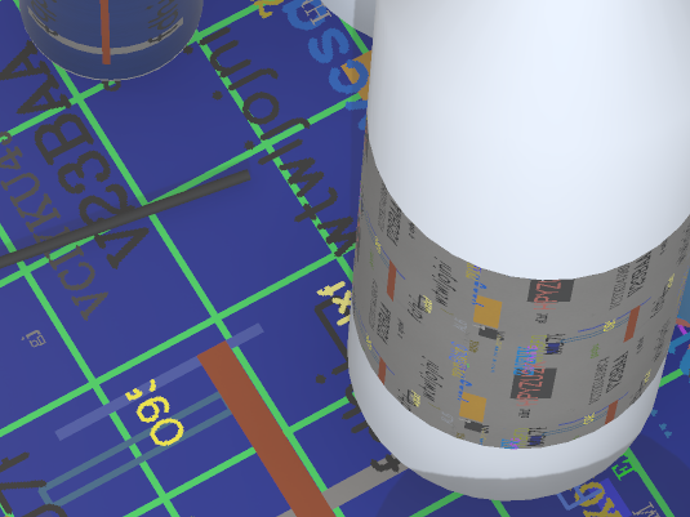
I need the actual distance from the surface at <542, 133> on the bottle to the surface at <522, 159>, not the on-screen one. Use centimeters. About 1.3 cm.
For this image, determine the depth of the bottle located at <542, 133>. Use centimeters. About 104.3 cm.
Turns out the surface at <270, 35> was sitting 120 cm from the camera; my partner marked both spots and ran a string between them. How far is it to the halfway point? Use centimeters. 60 cm.
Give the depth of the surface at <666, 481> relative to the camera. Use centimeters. About 115.4 cm.
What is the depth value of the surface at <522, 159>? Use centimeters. About 96.4 cm.
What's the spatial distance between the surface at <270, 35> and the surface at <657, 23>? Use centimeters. About 27.2 cm.
